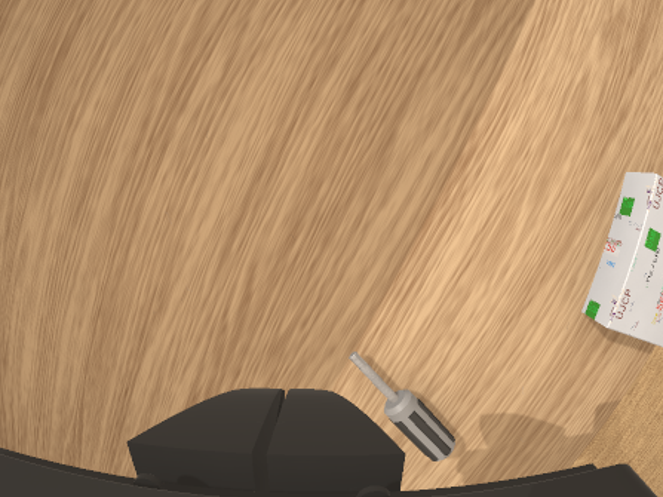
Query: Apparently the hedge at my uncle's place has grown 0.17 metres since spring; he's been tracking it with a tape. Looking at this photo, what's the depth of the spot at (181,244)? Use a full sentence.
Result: The z-distance from the camera to the spot at (181,244) is 0.237 metres.
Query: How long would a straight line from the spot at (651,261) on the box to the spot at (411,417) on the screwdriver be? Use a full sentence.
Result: The vector from the spot at (651,261) on the box to the spot at (411,417) on the screwdriver has a length of 0.19 metres.
